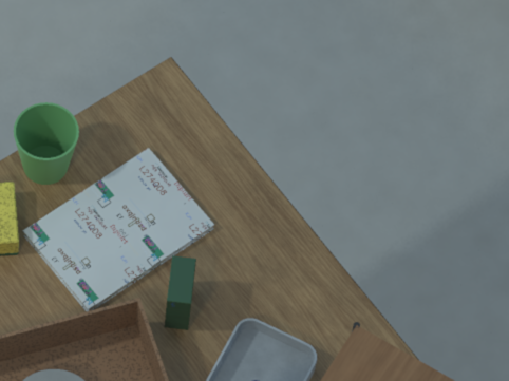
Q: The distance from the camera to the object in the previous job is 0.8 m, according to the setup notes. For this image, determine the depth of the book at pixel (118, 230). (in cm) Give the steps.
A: True span ≈ 21.0 cm
Edge pixels: (55, 272), (182, 187)
Span in the image = sqrt((182 - 55)^2 + (272 - 187)^2) = 153 px
Focal length ≈ 3460 px
Distance = focal length * true span / span in the image = 3460 * 21.0 / 153 = 474.9 cm
